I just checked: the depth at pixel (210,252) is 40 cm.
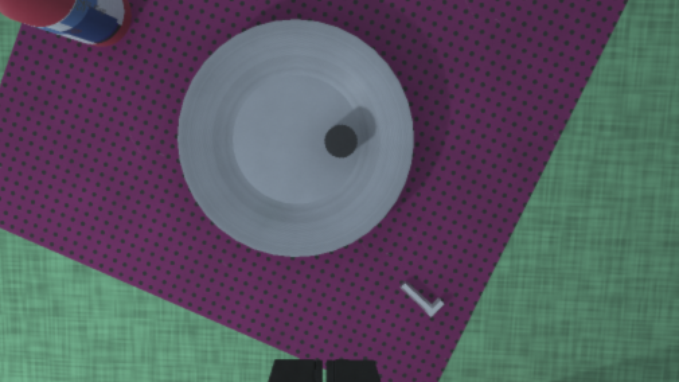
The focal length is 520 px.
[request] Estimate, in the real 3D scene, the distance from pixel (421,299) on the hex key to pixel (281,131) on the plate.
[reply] 16.6 cm
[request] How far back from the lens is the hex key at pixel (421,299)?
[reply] 39.9 cm
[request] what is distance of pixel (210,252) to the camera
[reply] 40 cm
